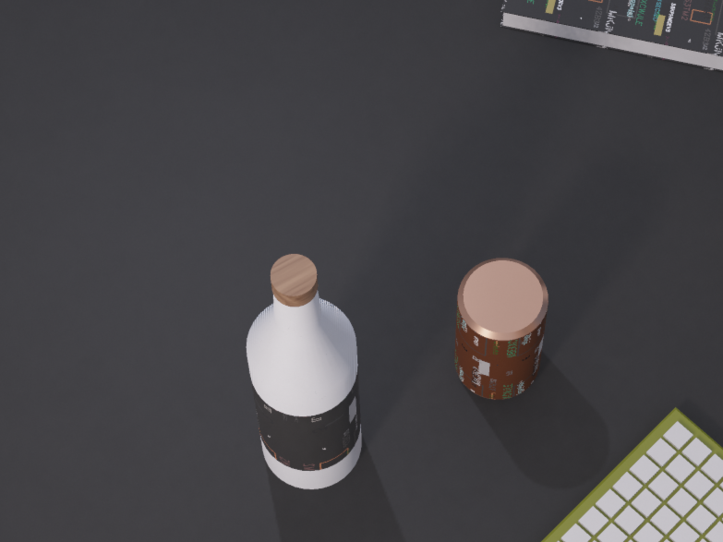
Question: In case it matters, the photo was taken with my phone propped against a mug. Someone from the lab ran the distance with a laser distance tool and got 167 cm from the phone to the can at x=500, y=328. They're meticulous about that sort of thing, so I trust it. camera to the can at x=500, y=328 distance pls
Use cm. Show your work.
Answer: Depth: about 167.0 cm (given)
Answer: 167.0 cm
